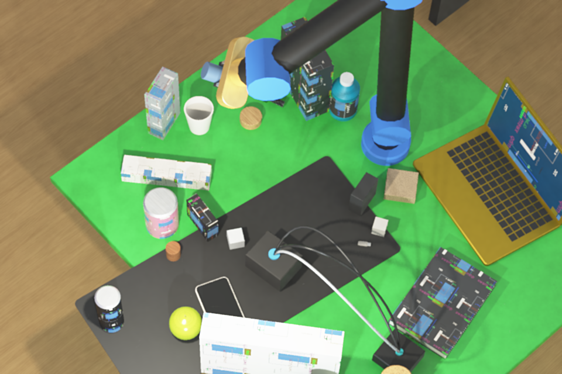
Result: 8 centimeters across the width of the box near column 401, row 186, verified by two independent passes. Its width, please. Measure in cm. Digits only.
8

